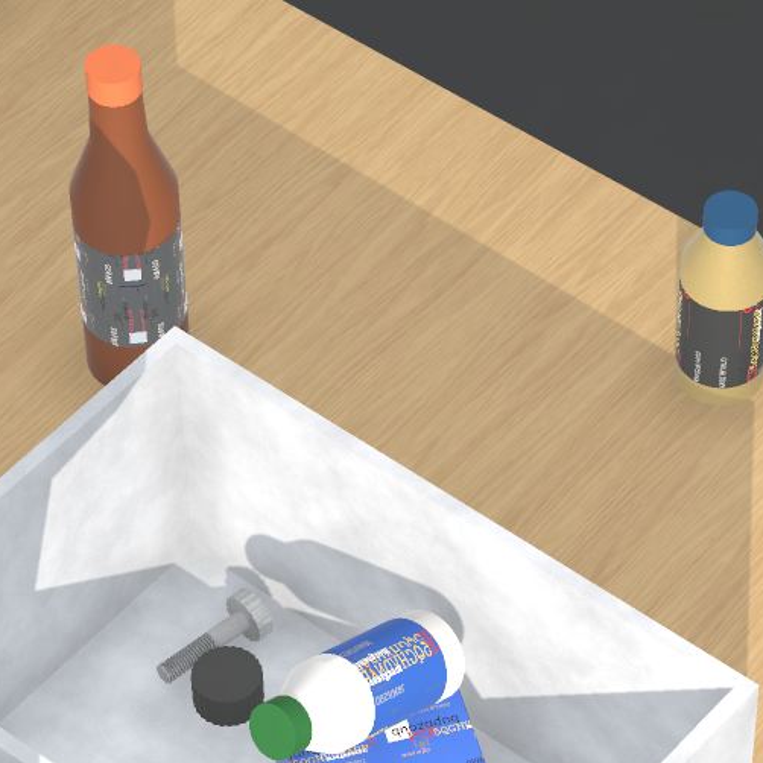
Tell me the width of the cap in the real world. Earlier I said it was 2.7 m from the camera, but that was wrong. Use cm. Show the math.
Depth: about 223.8 cm
Endpoints: (191, 689), (261, 683)
Apparent size = sqrt((261 - 191)^2 + (689 - 683)^2) = 70 px
Focal length: about 4200 px
Real size = depth * apparent size / focal length = 223.8 * 70 / 4200 = 3.7 cm
